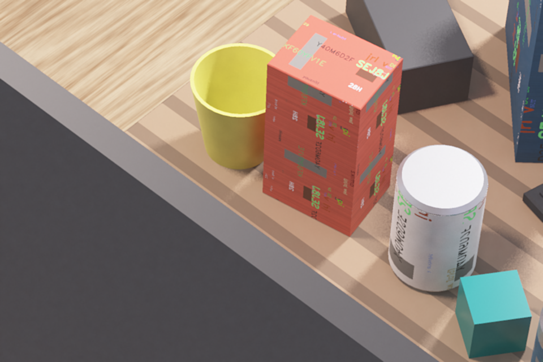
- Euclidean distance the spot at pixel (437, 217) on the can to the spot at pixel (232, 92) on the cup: 0.26 m.
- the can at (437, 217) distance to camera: 1.78 m.
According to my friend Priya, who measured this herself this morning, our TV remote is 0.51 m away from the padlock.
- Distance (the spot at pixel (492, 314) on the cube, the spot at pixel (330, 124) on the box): 0.2 m.
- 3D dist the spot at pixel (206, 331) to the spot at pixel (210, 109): 0.6 m.
